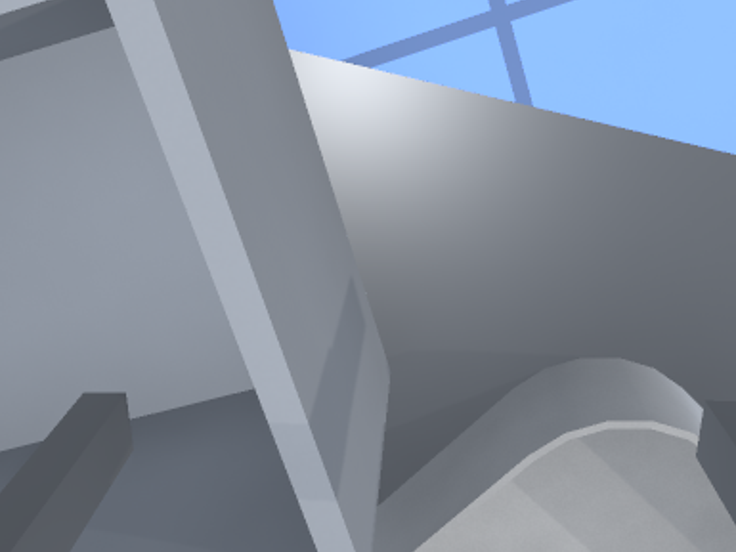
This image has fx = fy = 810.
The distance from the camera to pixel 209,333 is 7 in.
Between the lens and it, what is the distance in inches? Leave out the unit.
7

